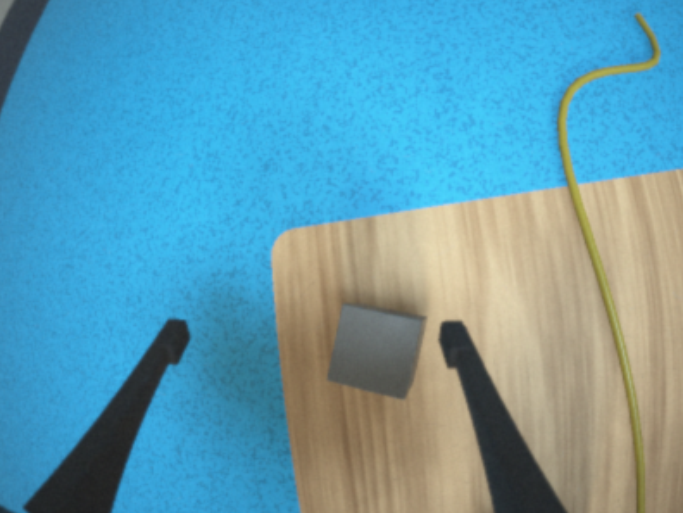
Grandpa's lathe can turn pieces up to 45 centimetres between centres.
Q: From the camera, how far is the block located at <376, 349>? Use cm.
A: 16.4
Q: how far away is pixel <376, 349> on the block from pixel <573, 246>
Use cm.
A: 11.3
